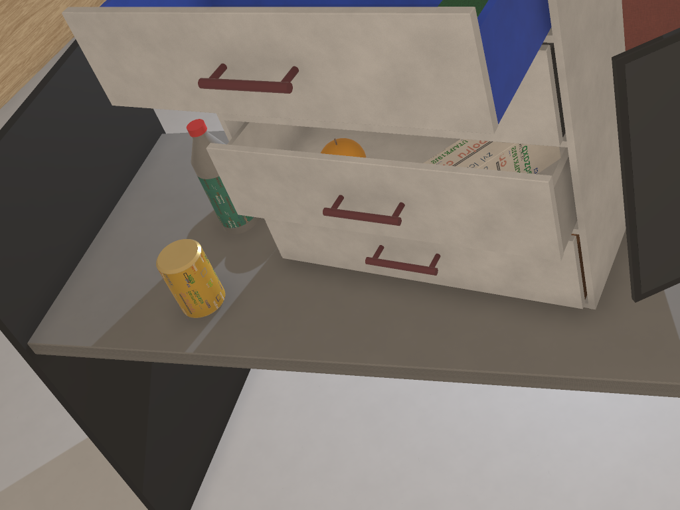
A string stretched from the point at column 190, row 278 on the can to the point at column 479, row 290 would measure 43 cm.
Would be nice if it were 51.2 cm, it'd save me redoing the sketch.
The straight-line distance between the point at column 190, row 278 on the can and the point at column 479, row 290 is 43 cm.
